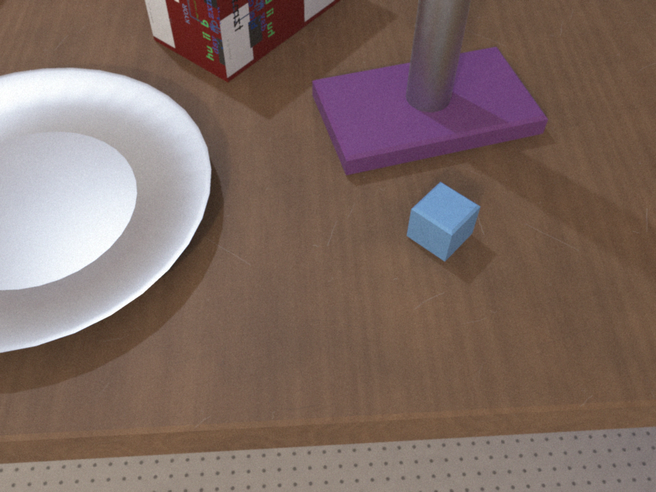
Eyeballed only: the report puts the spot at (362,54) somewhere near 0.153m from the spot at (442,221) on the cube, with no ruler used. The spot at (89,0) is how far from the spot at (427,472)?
~0.703m
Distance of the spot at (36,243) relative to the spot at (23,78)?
~0.116m
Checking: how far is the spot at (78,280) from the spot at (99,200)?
~0.053m
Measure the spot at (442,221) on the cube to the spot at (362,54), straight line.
~0.161m
